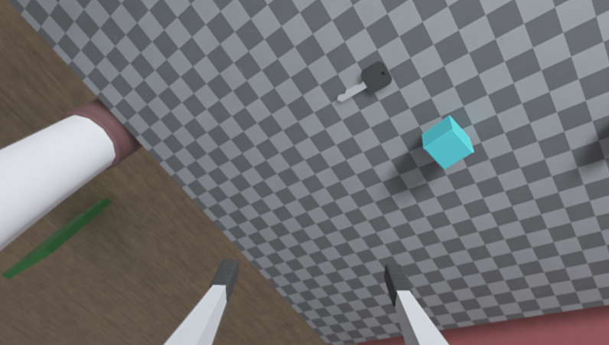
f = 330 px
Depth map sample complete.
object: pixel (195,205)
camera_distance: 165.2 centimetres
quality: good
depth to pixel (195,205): 165.2 centimetres
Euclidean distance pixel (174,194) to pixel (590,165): 161.2 centimetres
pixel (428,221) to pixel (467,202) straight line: 5.8 centimetres
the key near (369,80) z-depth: 36.7 centimetres
